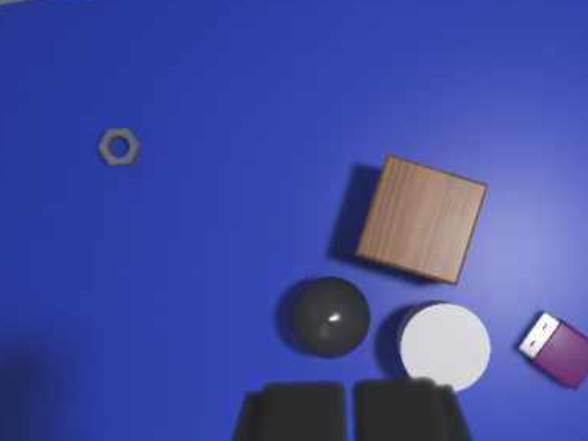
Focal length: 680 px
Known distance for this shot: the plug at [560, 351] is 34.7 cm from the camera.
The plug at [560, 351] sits 34.7 cm from the camera.
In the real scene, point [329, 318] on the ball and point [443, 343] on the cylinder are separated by 5.7 cm, point to point.
